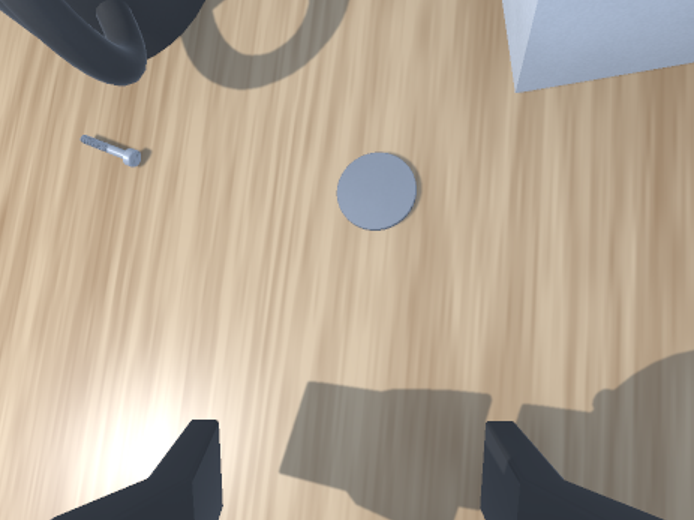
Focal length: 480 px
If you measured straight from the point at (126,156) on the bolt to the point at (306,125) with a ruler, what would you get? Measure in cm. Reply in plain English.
Straight-line distance, the point at (126,156) on the bolt to the point at (306,125): 6 cm.
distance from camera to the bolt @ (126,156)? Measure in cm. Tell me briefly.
The camera is separated from the bolt @ (126,156) by 15 cm.
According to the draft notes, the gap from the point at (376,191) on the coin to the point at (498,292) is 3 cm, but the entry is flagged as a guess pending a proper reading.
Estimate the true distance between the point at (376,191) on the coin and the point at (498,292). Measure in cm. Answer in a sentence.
In the real scene, the point at (376,191) on the coin and the point at (498,292) are separated by 4 cm, point to point.
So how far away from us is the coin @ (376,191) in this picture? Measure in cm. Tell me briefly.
The depth at the coin @ (376,191) is 14 cm.
